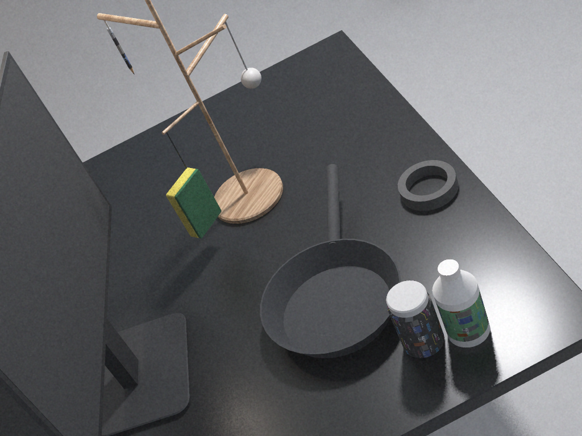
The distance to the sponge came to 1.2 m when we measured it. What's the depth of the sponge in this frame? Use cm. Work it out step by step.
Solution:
Distance = 120.0 cm (given)
So the depth is 120.0 cm.
